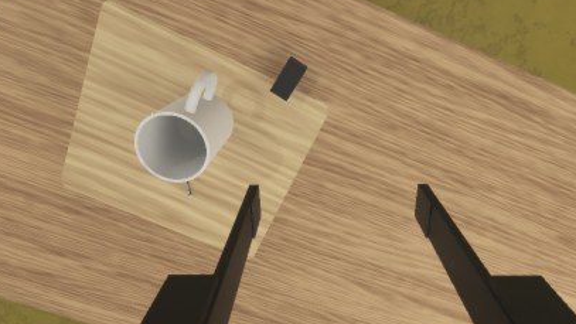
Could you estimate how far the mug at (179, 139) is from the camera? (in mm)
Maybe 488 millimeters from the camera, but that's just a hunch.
401 millimeters
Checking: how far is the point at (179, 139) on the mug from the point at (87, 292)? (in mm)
307 millimeters
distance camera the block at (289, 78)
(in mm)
352 millimeters
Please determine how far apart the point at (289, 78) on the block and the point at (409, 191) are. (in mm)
209 millimeters
